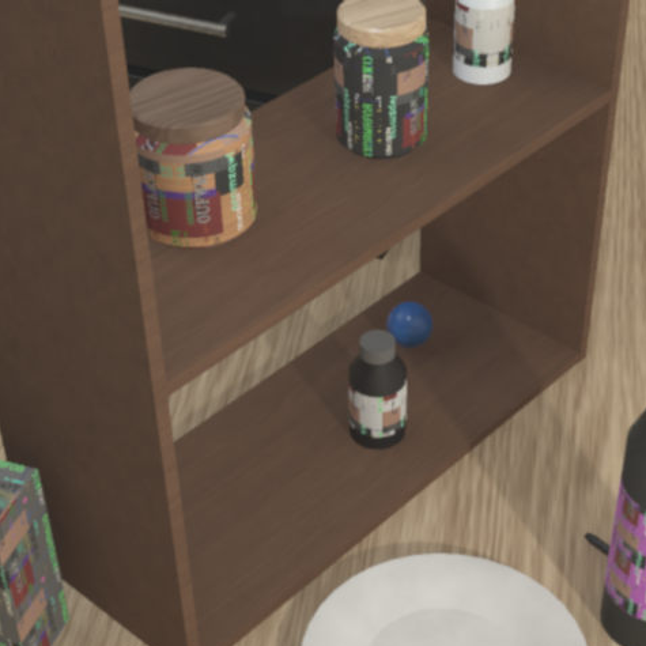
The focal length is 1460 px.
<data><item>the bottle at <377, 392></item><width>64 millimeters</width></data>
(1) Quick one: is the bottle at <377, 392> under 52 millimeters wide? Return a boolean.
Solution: false
